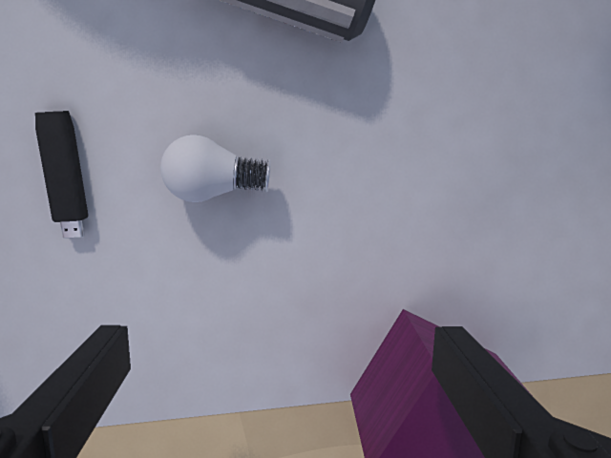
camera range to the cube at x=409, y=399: 5.9 in.
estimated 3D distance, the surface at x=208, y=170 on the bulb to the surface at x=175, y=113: 1.3 in.
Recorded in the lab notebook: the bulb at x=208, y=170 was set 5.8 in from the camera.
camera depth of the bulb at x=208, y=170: 5.8 in.
